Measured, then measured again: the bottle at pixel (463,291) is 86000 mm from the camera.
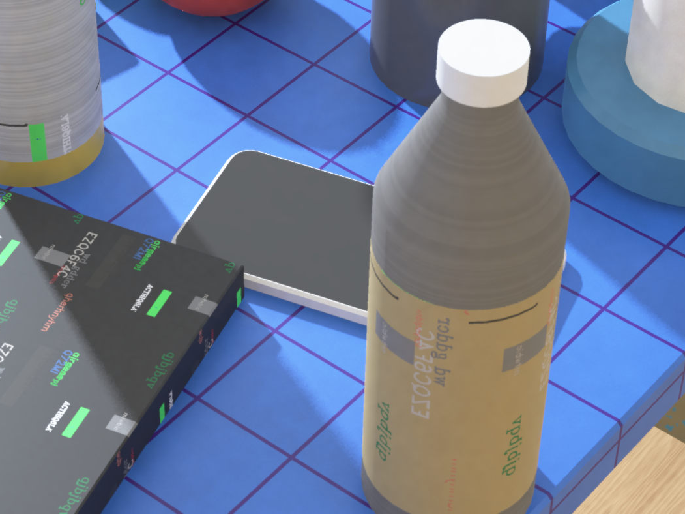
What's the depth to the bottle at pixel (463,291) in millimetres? It looks closer to 735 mm, so I'd double-check that 86000 mm.
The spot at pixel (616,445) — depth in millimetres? 885 mm.
